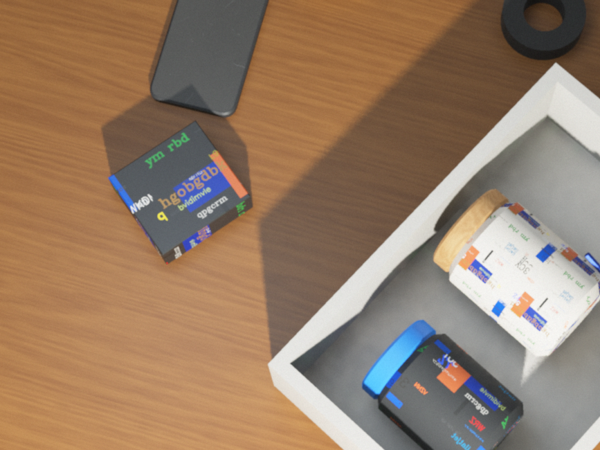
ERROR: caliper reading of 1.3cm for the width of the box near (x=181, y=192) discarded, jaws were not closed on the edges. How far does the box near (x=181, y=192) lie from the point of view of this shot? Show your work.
Actual size ≈ 7.8 cm
Edges: (136, 221), (225, 162)
Size in pixels = √((225 - 136)² + (221 - 162)²) = 107 px
Focal length ≈ 1610 px
Distance from the camera = focal length · actual size / size in pixels = 1610 · 7.8 / 107 = 117.4 cm
